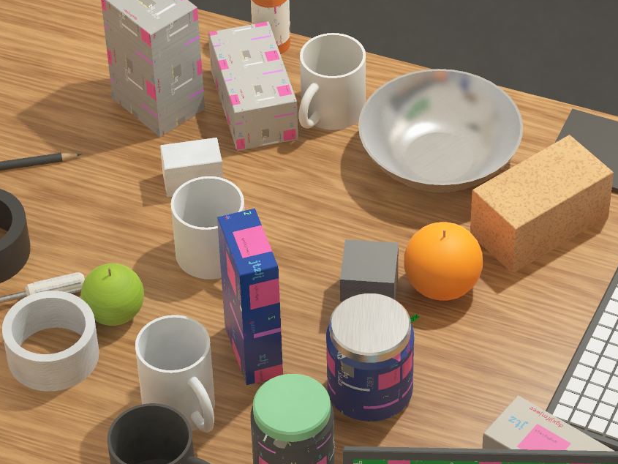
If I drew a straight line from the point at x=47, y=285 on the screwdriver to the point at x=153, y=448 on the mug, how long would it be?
25 centimetres

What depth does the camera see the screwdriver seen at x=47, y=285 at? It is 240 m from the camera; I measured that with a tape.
It looks closer to 239 centimetres, so I'd double-check that 240 m.

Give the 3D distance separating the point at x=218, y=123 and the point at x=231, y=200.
18 centimetres

